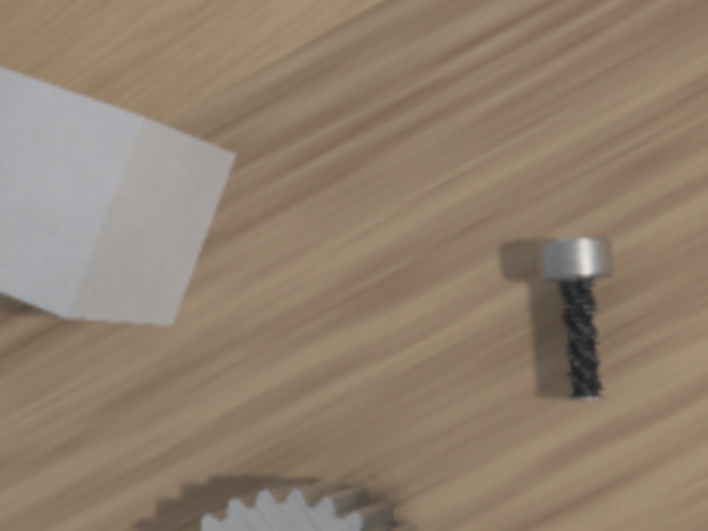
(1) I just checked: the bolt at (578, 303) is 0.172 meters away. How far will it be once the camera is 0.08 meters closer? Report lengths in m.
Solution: 0.092 meters
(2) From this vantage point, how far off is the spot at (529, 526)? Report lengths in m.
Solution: 0.179 meters
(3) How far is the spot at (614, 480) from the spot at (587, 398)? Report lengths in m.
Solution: 0.015 meters
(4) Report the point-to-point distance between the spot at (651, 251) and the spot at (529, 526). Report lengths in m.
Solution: 0.044 meters
